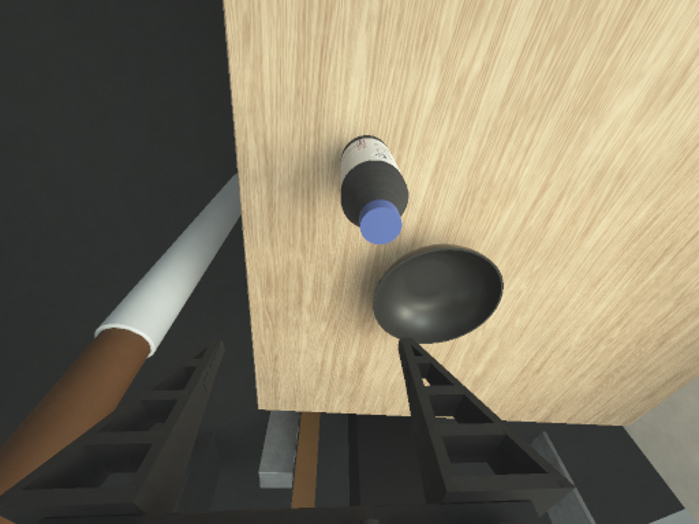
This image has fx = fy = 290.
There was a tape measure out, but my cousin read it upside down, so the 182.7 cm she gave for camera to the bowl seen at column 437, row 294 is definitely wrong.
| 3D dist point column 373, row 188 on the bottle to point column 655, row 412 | 92.2 cm |
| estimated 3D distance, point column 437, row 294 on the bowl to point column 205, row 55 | 92.9 cm |
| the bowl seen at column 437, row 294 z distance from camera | 45 cm |
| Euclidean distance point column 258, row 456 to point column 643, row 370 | 262.7 cm |
